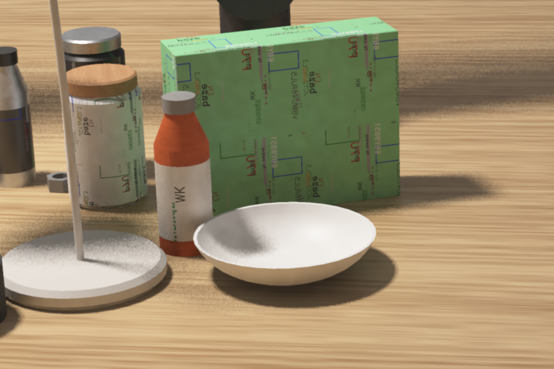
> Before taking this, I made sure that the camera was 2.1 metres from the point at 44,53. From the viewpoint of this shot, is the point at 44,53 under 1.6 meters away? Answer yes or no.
no
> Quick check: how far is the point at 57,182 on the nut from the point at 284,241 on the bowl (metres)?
approximately 0.27 meters
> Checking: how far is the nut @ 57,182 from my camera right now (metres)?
approximately 1.61 meters
